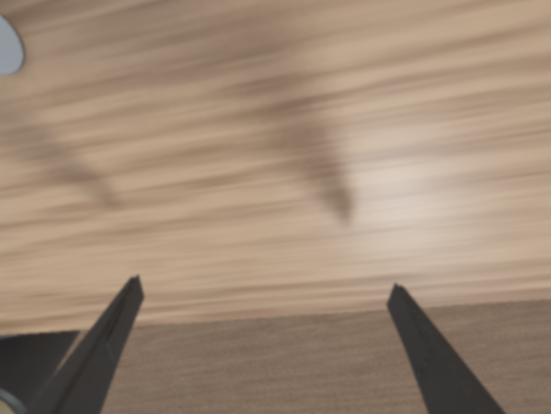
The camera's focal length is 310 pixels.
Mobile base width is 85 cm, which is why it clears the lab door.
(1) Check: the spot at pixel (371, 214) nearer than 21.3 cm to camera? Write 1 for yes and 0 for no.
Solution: 1
